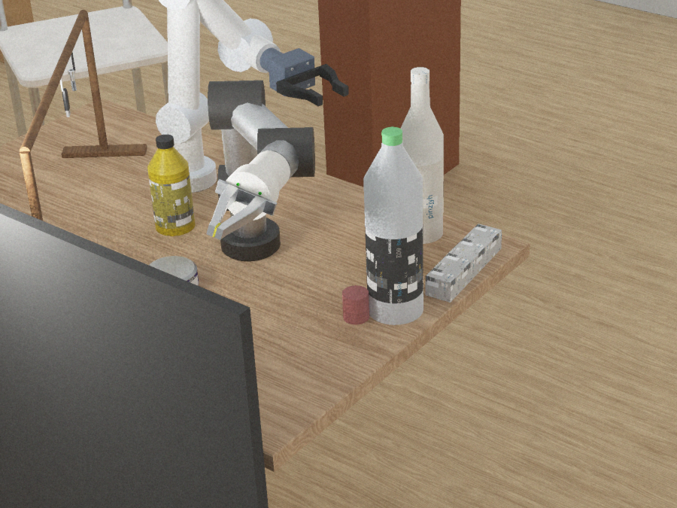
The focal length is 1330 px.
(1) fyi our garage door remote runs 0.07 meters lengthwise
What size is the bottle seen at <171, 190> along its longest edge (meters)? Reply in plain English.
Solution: The span of the bottle seen at <171, 190> along its longest direction is 0.18 meters.
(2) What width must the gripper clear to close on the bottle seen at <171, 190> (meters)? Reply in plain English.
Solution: The width of the bottle seen at <171, 190> is 0.07 meters.
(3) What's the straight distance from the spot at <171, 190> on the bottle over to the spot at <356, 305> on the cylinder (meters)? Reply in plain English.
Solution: Going straight from the spot at <171, 190> on the bottle to the spot at <356, 305> on the cylinder covers 0.43 meters.
